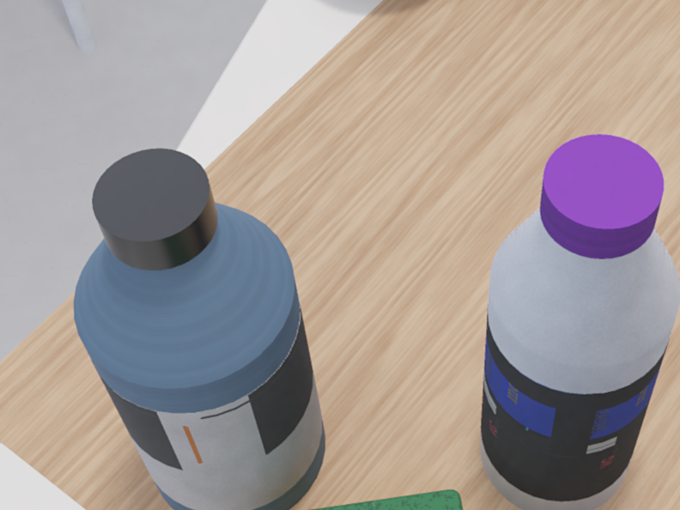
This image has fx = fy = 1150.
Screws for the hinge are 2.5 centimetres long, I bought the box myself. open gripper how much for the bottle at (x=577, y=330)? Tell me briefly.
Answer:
5.1 centimetres or so.
